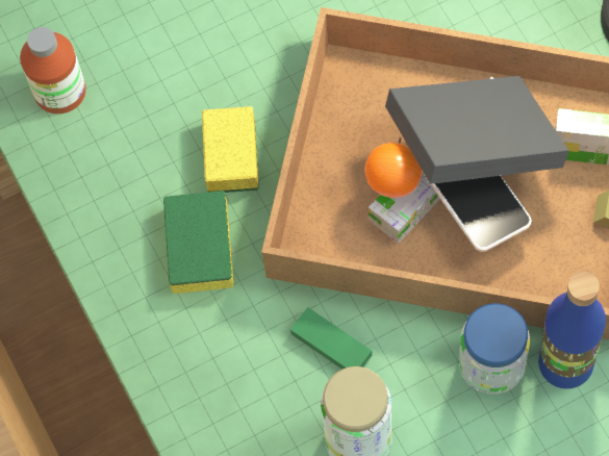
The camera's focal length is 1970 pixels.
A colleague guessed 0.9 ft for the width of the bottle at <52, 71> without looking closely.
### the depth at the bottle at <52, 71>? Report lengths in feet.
It's roughly 7 ft from the lens.

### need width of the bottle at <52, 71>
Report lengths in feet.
Around 0.2 ft, I'd say.

